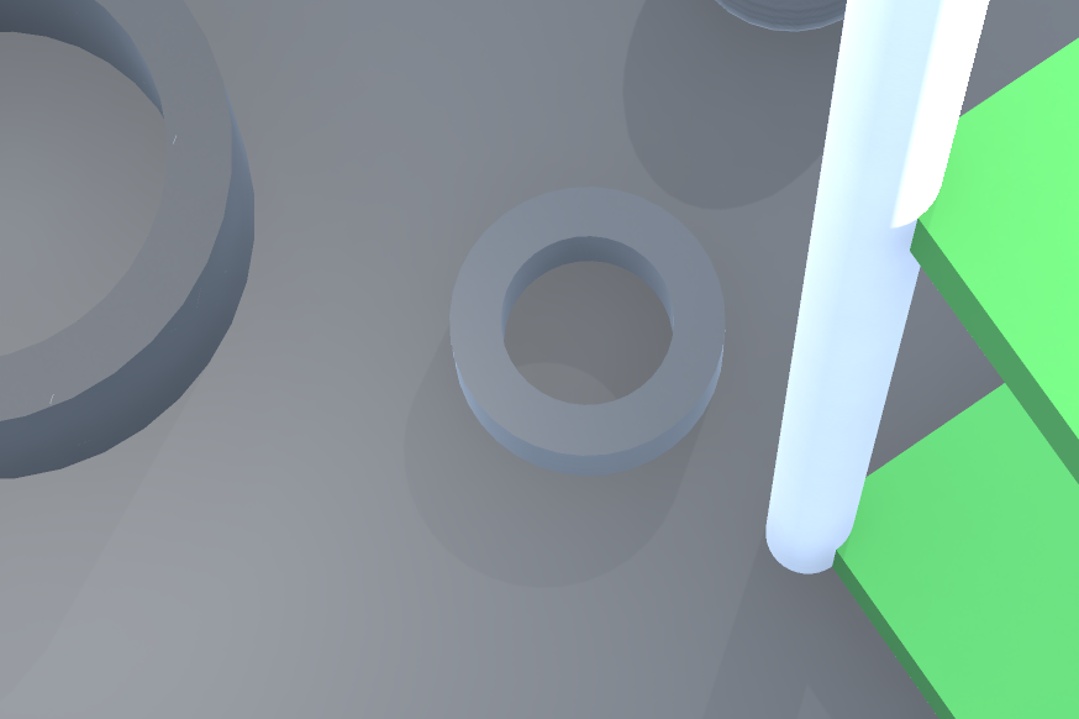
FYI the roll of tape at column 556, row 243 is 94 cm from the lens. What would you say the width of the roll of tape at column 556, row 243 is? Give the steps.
Distance from the camera ≈ 94.0 cm (from the question)
Endpoints: (451, 331), (724, 331)
Span in pixels = 724 − 451 = 273 px
Focal length ≈ 4370 px
Actual span = distance from the camera × span in pixels / focal length = 94.0 × 273 / 4370 = 5.9 cm
